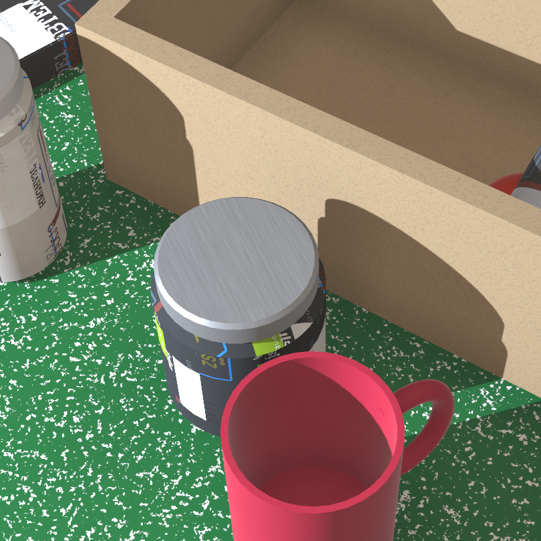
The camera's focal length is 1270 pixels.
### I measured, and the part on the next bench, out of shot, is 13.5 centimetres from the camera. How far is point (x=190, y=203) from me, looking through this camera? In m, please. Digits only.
0.701

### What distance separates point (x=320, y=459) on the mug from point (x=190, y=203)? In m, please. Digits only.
0.17

